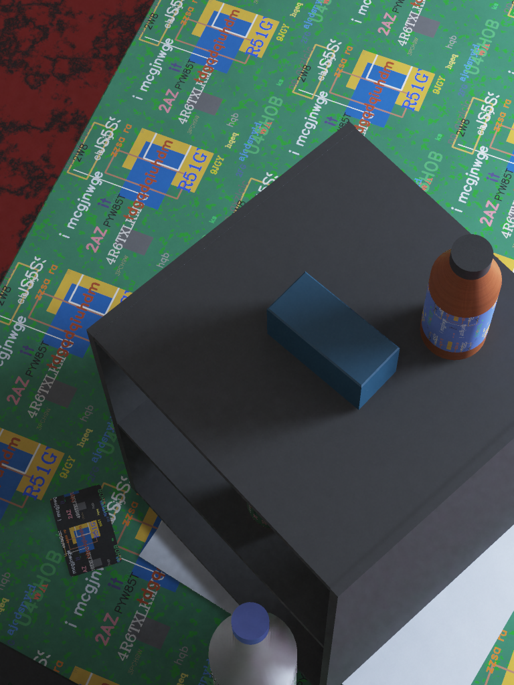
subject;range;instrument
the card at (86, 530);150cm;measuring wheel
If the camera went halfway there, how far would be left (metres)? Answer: 0.75 m
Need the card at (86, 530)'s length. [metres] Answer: 0.083 m
